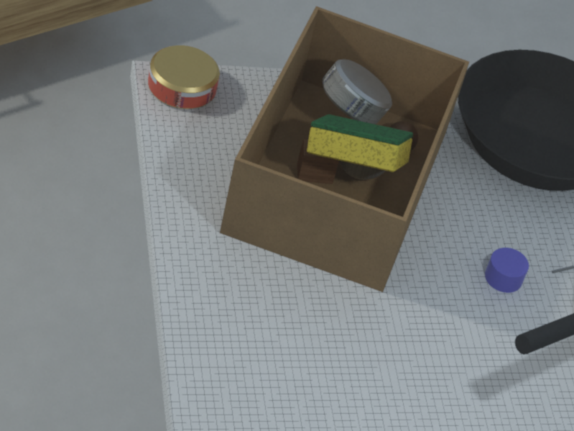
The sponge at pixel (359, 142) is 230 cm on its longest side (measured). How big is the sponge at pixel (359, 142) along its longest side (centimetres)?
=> 230 cm can't be right. It looks like about 12 cm.
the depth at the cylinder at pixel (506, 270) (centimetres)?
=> 192 cm
